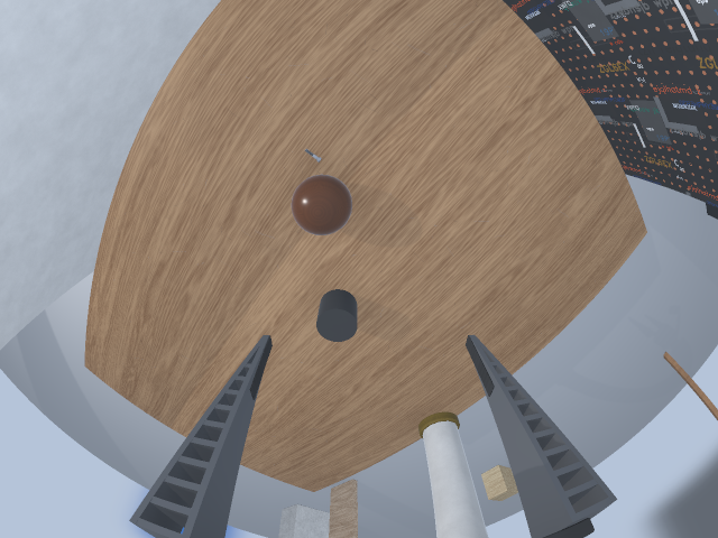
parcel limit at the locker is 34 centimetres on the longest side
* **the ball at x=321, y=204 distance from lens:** 29.8 centimetres.
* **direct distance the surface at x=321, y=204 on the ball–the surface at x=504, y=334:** 38.2 centimetres.
